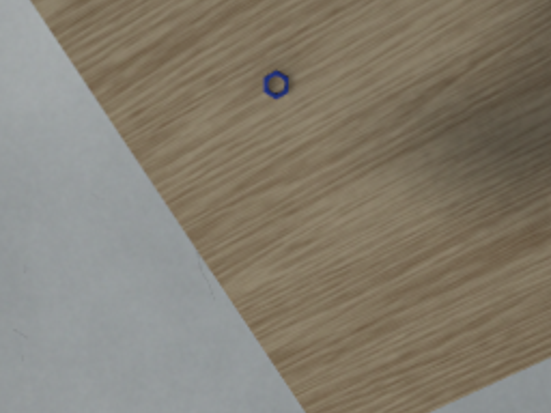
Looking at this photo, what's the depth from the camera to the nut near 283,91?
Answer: Approx. 326 mm
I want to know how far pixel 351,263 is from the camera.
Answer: Approx. 363 mm
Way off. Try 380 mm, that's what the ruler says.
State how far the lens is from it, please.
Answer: 380 mm
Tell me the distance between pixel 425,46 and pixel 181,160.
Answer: Approx. 150 mm
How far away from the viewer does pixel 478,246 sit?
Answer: Approx. 377 mm
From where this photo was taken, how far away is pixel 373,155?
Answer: Approx. 360 mm
